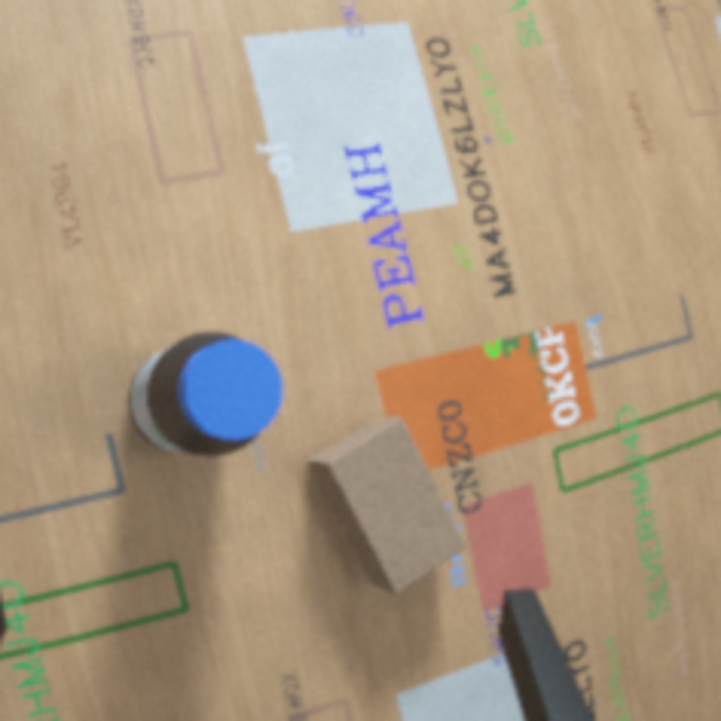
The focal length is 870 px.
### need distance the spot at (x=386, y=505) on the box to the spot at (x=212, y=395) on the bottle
around 5.1 inches

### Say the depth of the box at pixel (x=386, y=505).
around 14.1 inches

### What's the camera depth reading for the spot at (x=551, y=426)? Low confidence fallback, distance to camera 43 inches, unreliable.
around 16.7 inches

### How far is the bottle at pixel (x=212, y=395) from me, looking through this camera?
around 10 inches

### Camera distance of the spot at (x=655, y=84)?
around 18.6 inches

